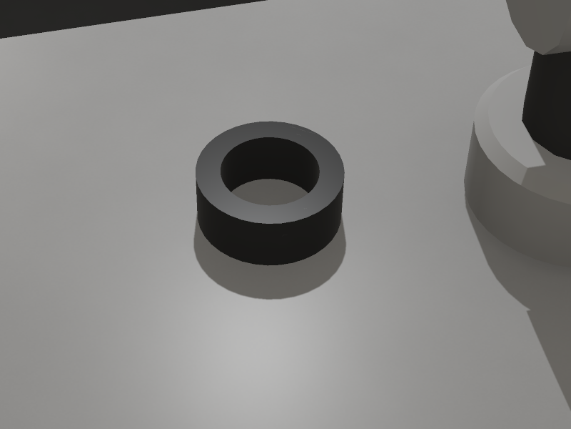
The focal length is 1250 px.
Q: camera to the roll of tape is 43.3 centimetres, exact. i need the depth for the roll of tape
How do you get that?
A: Depth ≈ 43.3 cm (from the question)
So the depth is 43.3 cm.
